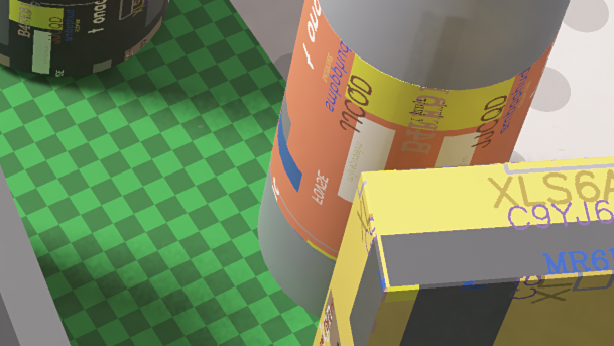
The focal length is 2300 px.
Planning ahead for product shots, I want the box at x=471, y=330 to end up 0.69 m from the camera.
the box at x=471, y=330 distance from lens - 0.645 m.
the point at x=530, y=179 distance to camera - 0.64 m.
